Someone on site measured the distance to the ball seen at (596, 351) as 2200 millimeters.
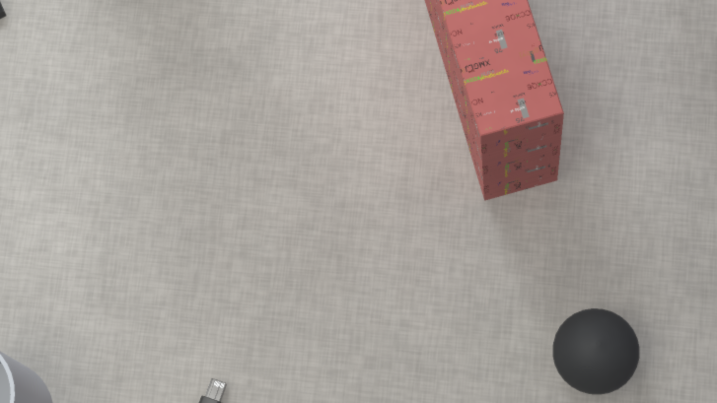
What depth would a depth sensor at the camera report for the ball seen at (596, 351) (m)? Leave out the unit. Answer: 2.2
